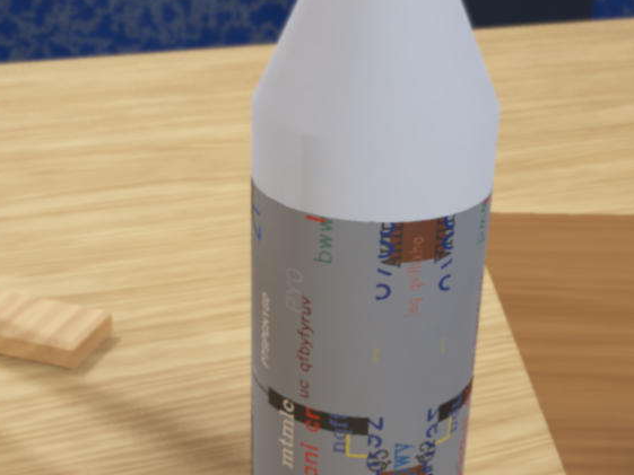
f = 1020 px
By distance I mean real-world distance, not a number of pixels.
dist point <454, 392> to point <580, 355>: 6in
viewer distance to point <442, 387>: 10in
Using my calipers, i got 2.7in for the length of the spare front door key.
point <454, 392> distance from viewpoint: 10.2in
